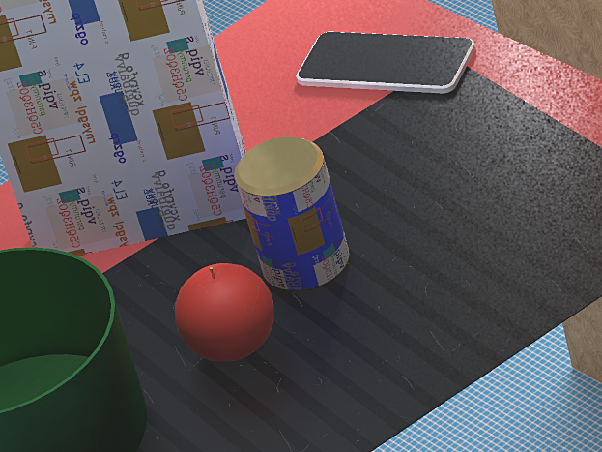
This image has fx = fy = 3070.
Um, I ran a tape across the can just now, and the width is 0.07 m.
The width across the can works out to 0.07 m.
